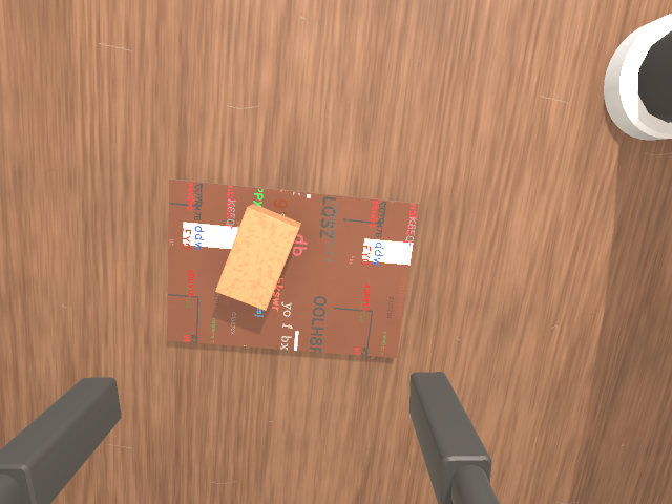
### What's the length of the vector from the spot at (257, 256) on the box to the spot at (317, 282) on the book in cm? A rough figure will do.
6 cm.

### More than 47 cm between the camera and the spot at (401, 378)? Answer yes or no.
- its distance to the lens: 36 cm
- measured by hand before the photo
No.

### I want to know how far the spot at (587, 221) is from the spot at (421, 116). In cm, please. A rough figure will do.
17 cm.

